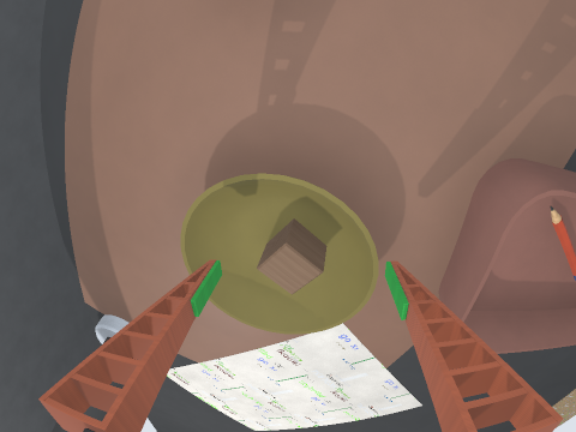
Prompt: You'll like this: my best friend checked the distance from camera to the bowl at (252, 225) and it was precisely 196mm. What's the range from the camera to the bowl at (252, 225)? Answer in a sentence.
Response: The bowl at (252, 225) is at a depth of 196mm.

